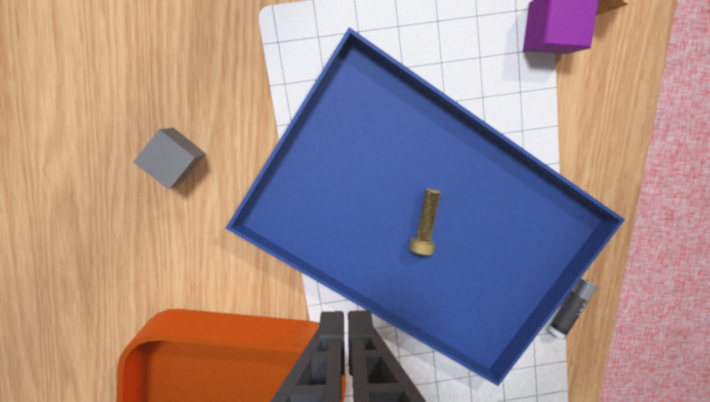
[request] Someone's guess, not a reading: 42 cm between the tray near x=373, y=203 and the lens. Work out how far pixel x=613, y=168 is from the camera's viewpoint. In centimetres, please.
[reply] 34.2 cm.
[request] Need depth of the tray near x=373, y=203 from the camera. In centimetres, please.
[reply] Roughly 33 cm.
